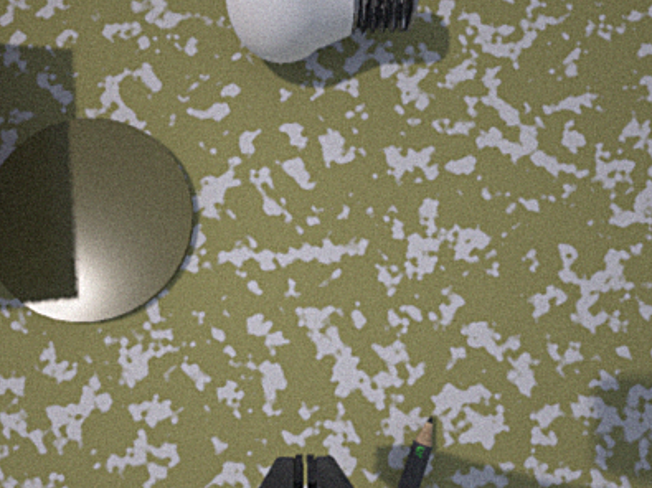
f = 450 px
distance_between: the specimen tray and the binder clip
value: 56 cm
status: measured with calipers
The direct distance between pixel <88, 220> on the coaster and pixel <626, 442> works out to 25.2 cm.
